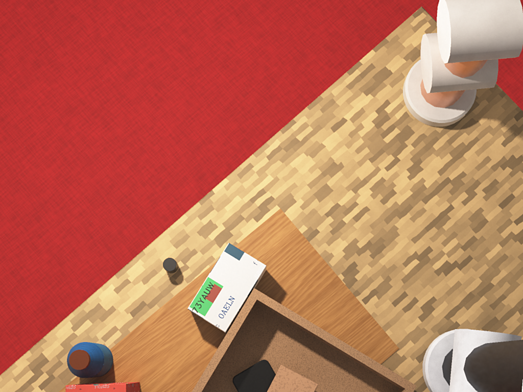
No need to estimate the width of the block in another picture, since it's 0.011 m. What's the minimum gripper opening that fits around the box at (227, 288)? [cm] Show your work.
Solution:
Depth ≈ 162.6 cm
Endpoints: (208, 275), (247, 300)
Size in the image = √((247 - 208)² + (300 - 275)²) = 46 px
Focal length ≈ 1010 px
Physical size = depth × size in the image / focal length = 162.6 × 46 / 1010 = 7.4 cm
